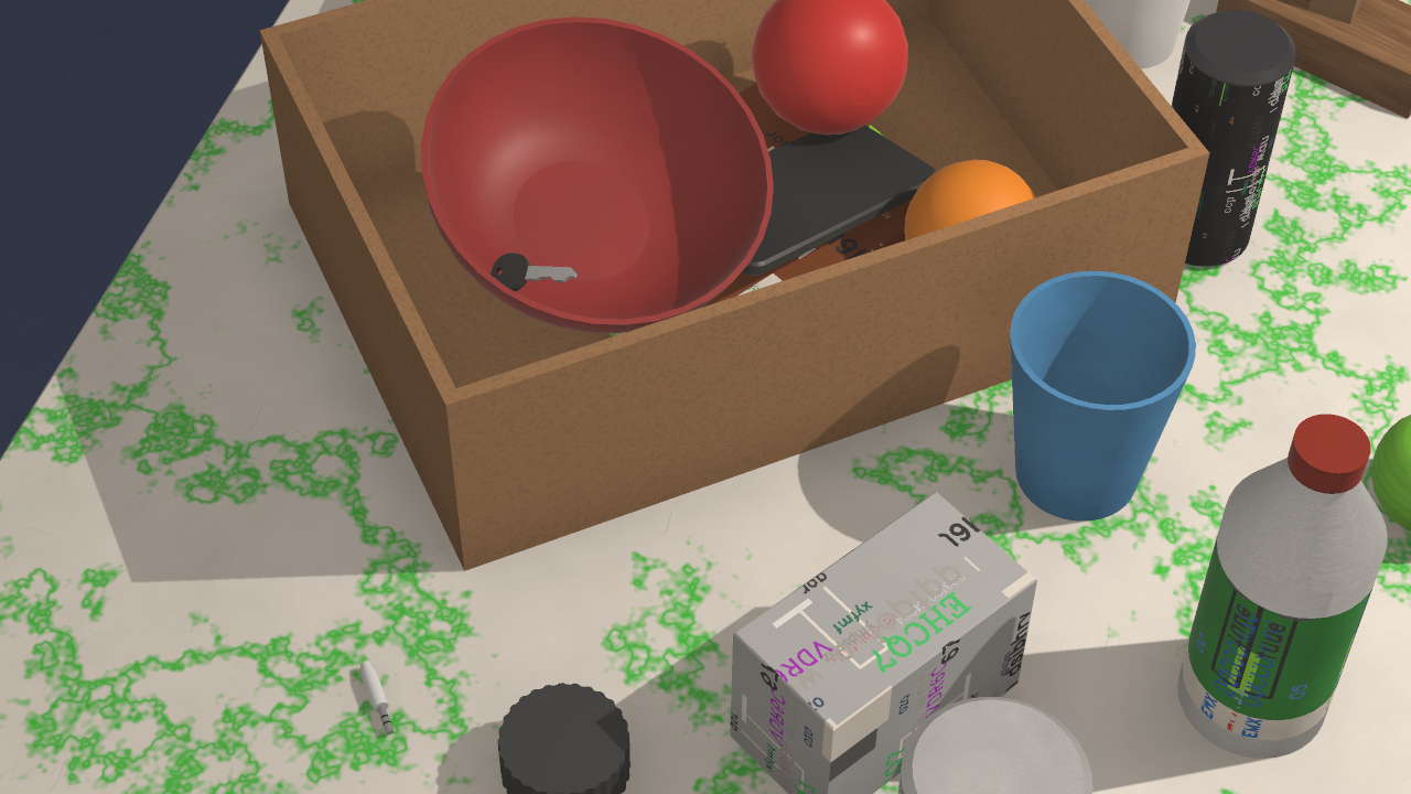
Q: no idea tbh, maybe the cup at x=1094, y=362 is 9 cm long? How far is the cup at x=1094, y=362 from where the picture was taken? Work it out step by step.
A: Physical span ≈ 11.5 cm
Edge pixels: (1029, 499), (1131, 278)
Span in the image = √((1131 − 1029)² + (499 − 278)²) = 243 px
Focal length ≈ 2490 px
Distance from the camera = focal length × physical span / span in the image = 2490 × 11.5 / 243 = 117.8 cm
